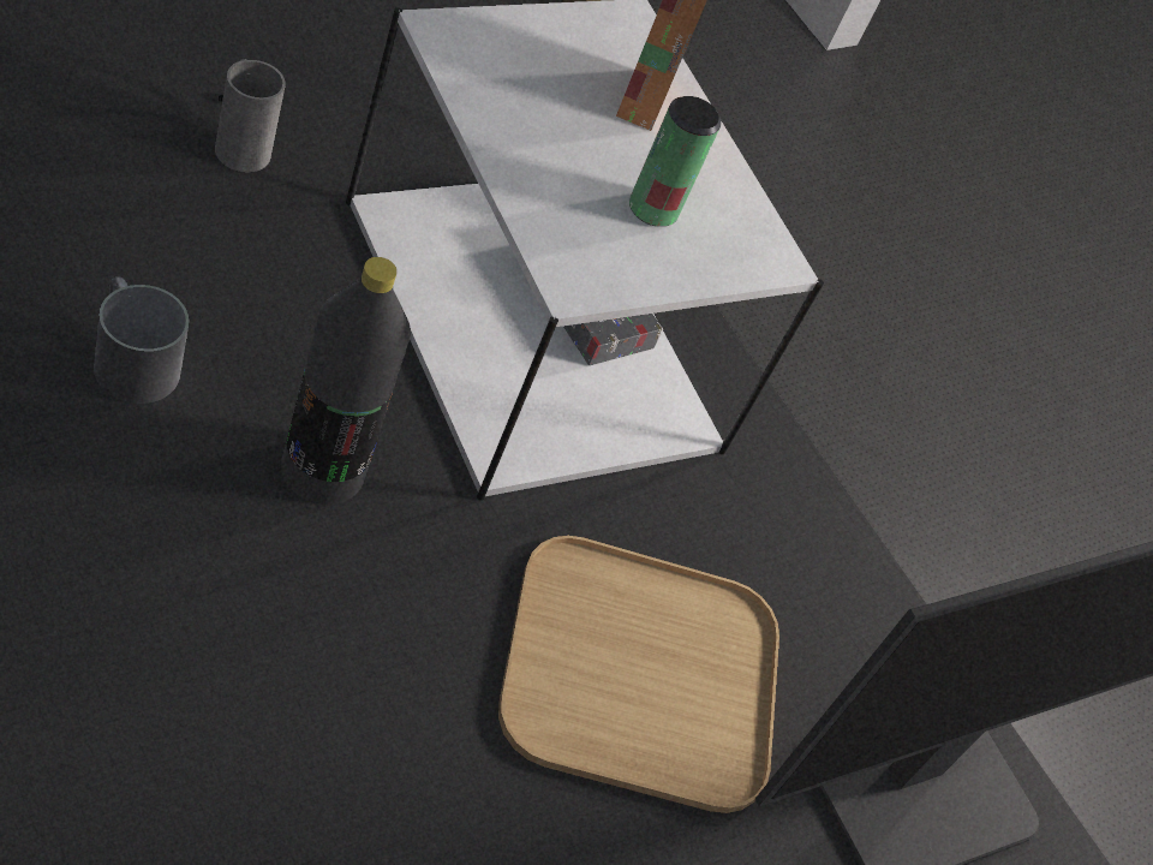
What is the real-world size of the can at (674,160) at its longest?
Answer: Approximately 0.5ft
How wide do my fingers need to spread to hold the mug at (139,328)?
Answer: Approximately 0.3ft
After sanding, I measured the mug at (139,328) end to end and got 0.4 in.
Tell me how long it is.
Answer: About 0.4ft, going by the photo. Is 0.4 in a typo?
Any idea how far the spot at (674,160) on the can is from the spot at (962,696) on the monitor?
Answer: Approximately 1.9ft
